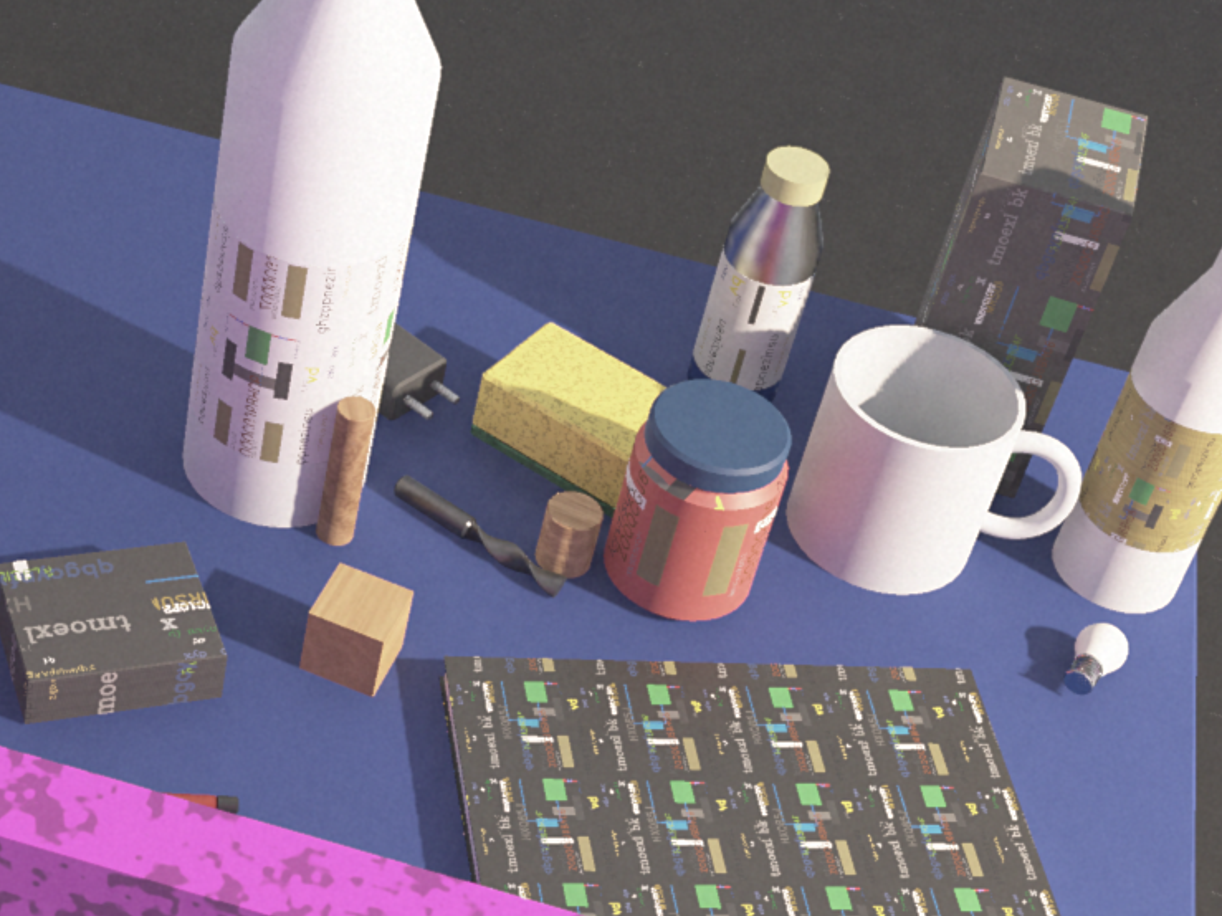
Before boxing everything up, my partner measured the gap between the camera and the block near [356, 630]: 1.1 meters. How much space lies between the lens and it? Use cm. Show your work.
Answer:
Depth ≈ 110.0 cm (as stated)
There's nothing to calculate: the depth is 110.0 cm.
